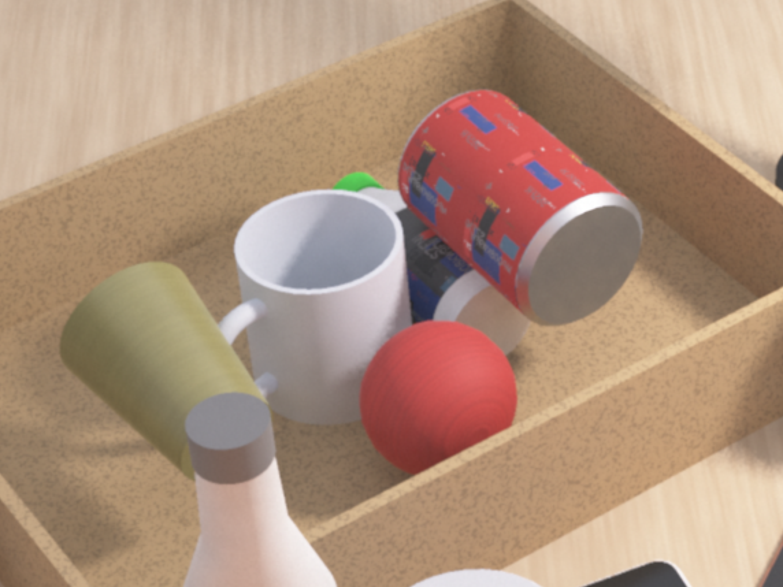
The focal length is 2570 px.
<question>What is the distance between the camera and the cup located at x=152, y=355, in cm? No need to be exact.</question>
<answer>114cm, roughly.</answer>
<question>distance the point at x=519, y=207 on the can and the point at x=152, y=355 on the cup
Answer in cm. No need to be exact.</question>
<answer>It comes to 18cm.</answer>
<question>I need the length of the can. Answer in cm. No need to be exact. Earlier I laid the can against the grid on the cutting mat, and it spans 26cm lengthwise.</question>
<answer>26cm end to end.</answer>
